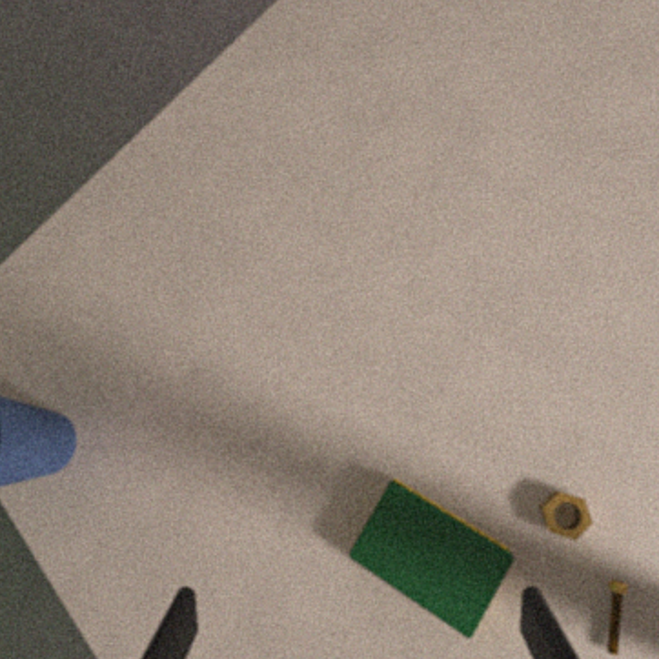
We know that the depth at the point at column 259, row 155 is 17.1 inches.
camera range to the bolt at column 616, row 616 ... 11.1 inches
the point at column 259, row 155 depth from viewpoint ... 17.1 inches
